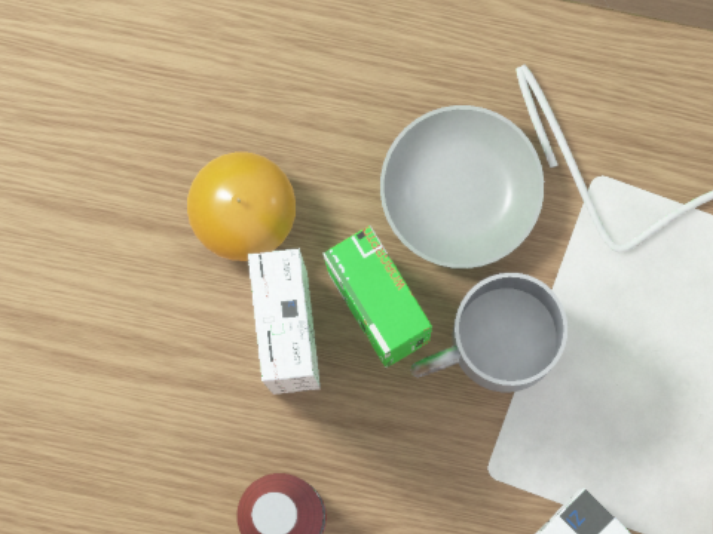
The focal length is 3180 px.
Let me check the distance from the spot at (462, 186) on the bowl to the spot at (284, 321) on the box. They're about 0.26 metres apart.
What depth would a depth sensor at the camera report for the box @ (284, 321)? Approximately 2.19 metres.
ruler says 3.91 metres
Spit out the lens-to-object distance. Using the given value, 3.91 metres.
